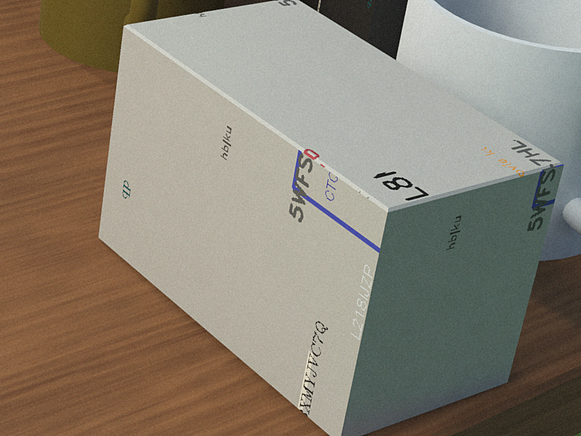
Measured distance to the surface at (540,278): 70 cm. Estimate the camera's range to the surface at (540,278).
The surface at (540,278) sits 70 cm from the camera.
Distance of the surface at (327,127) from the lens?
The camera depth at the surface at (327,127) is 58.2 cm.
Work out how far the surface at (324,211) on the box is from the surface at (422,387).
The straight-line distance between the surface at (324,211) on the box and the surface at (422,387) is 7.6 cm.
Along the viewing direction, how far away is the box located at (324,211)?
The camera depth at the box located at (324,211) is 56.3 cm.
